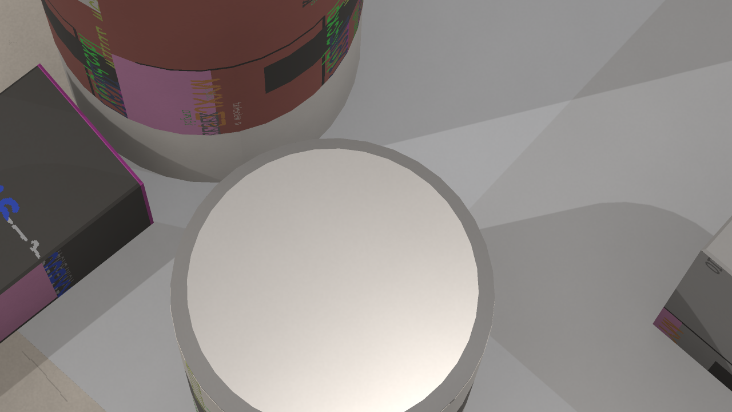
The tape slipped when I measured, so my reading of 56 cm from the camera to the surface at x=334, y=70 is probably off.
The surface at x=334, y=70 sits 52.9 cm from the camera.
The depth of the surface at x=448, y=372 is 43.3 cm.
